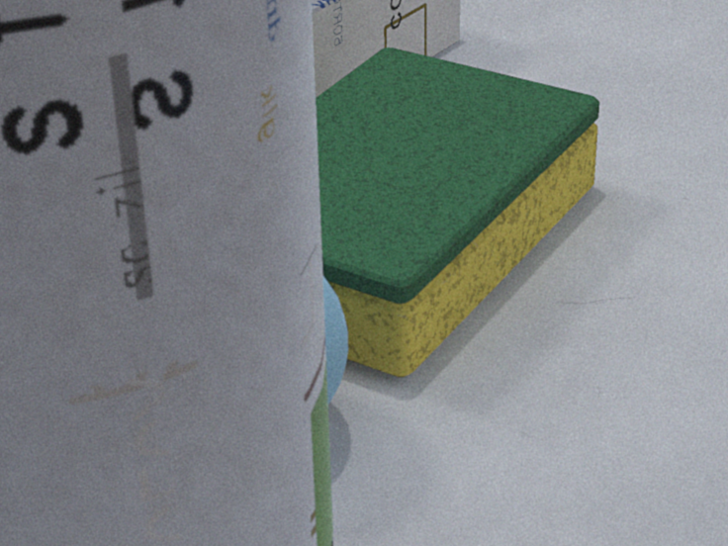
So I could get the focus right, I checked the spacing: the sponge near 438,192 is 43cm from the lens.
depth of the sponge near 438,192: 43cm
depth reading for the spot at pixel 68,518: 23cm
